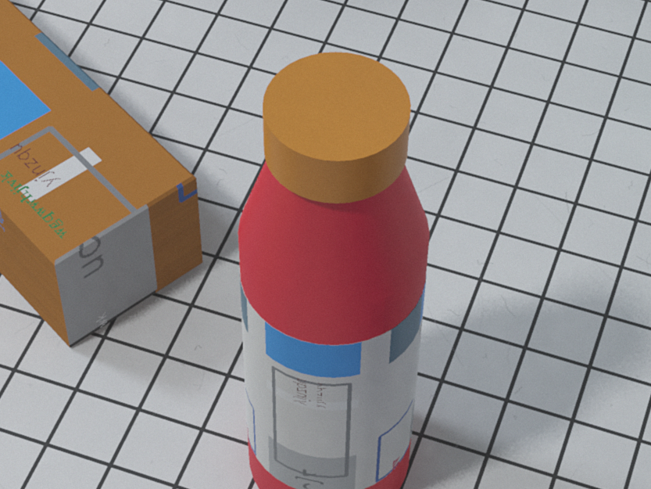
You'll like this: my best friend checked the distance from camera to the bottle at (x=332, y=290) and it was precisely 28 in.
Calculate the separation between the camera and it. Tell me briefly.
28 in.
